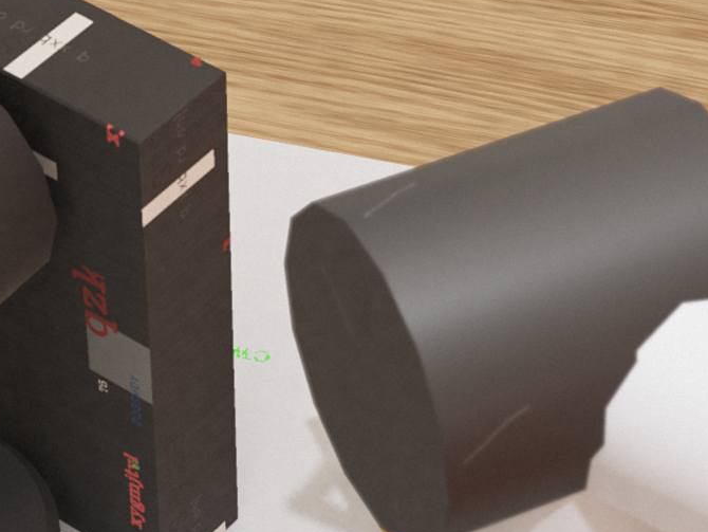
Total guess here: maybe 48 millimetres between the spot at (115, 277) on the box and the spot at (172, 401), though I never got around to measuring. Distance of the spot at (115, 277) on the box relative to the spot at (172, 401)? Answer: 54 millimetres
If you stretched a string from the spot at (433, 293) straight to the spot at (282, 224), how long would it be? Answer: 557 millimetres
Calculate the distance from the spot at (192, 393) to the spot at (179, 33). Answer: 1705 millimetres
